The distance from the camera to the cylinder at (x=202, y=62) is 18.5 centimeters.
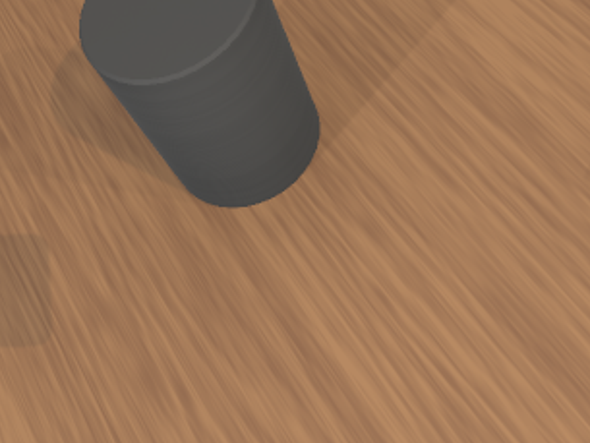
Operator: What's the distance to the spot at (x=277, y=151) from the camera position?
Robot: 22.4 centimeters from the camera.
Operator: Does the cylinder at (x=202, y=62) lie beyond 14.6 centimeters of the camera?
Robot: Yes
